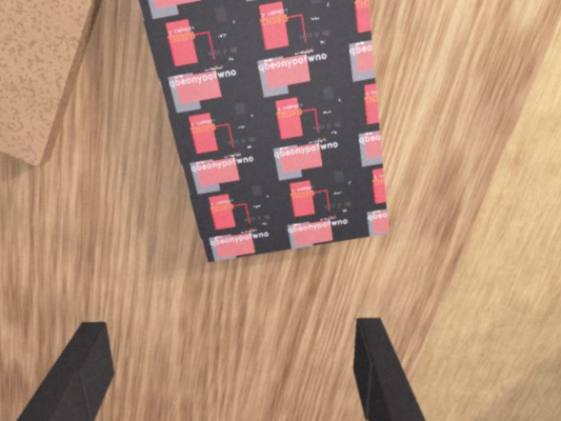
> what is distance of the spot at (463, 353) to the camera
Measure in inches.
53.9
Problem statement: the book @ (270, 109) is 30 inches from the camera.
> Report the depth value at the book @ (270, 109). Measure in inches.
30
